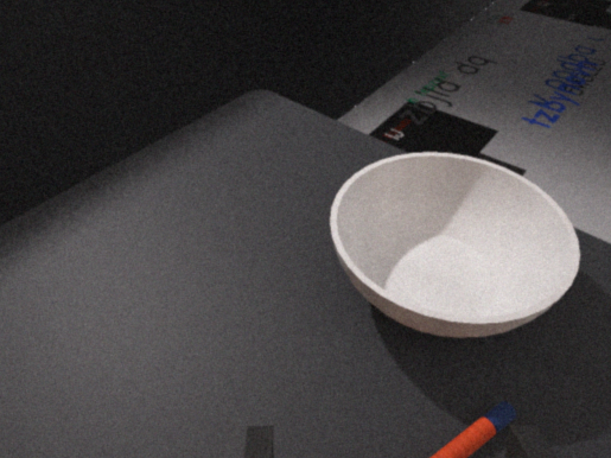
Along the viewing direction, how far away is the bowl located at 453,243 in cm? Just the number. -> 27.9
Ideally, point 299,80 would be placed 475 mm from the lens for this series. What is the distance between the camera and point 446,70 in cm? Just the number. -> 43.3
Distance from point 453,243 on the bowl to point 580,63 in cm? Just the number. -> 27.3
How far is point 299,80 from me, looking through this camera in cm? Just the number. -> 90.8
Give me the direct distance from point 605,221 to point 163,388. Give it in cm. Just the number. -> 26.3
